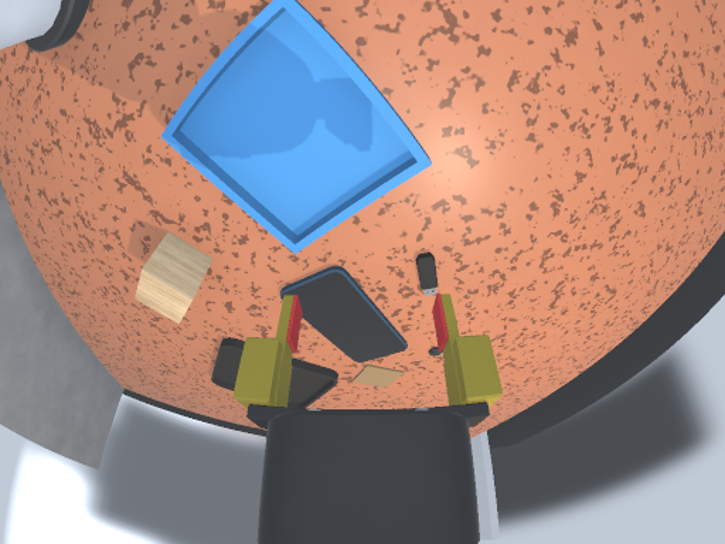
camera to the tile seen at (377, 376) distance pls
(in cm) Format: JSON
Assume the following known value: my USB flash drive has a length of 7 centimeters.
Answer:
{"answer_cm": 42}
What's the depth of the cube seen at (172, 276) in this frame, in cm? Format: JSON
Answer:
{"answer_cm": 22}
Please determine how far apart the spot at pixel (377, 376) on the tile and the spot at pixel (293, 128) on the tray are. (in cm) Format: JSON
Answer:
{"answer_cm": 35}
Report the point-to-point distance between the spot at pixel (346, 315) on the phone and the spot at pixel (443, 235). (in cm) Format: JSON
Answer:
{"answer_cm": 13}
